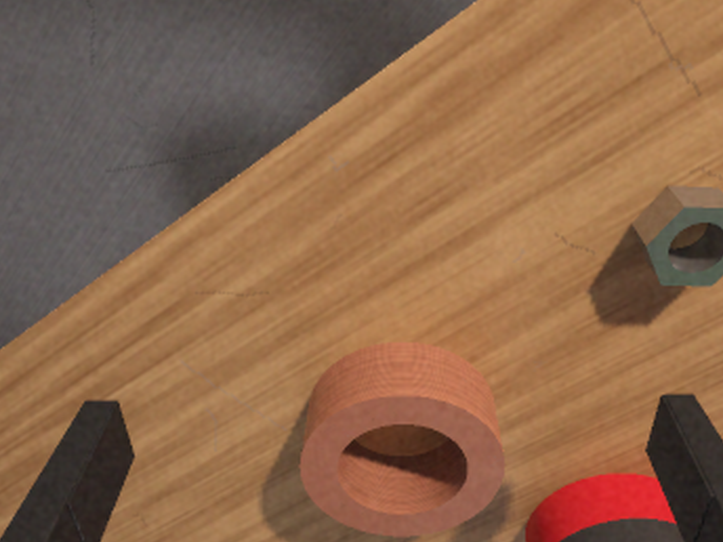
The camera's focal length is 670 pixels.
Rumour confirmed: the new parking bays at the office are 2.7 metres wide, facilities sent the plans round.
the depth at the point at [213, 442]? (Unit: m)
0.188 metres
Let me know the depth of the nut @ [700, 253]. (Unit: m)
0.144 metres
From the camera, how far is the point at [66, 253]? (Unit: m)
0.157 metres
